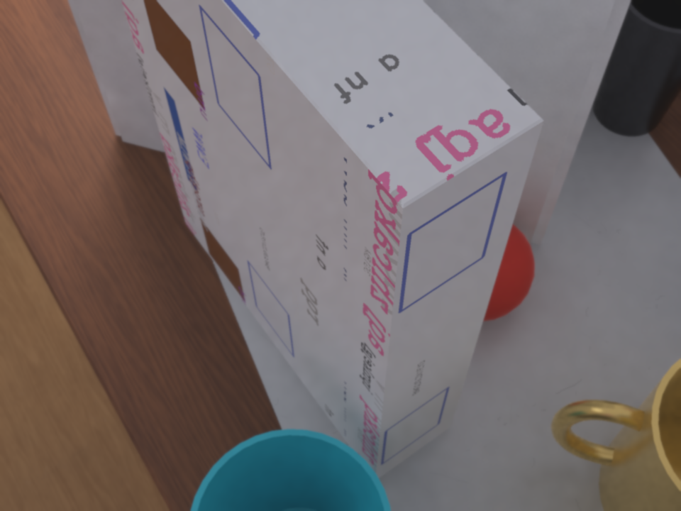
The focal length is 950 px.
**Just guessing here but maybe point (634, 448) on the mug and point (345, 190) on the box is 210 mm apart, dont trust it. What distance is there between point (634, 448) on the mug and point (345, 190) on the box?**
233 mm

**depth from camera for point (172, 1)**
356 mm

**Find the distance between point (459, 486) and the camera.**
517 mm

